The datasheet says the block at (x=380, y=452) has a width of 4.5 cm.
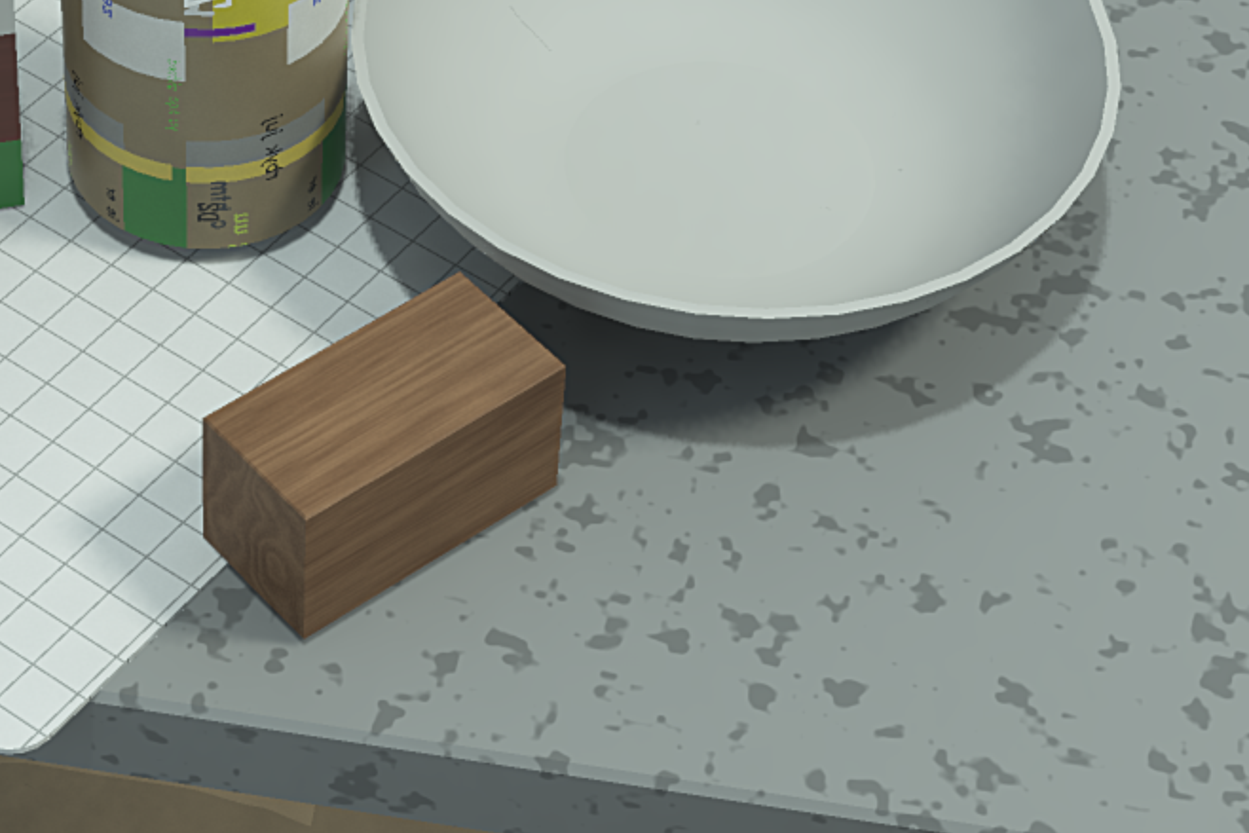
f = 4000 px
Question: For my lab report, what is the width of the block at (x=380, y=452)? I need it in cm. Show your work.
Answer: True size ≈ 4.5 cm (given)
No estimate is needed, so the answer is 4.5 cm.
